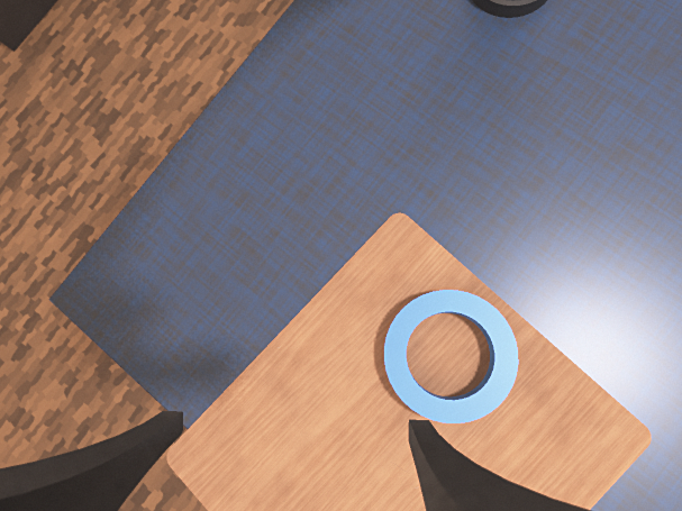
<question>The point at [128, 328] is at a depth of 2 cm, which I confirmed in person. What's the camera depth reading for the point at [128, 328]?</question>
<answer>About 50.1 cm, going by the photo. Is 2 cm a typo?</answer>
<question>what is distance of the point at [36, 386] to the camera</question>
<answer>128.5 cm</answer>
